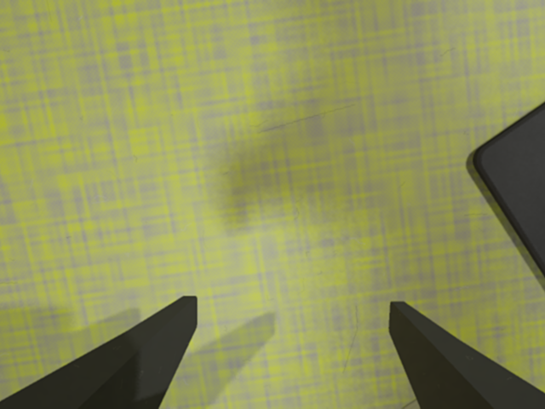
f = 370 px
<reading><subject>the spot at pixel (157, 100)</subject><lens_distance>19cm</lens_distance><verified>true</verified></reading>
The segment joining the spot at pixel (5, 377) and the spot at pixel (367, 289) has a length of 20cm.
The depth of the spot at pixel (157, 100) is 19cm.
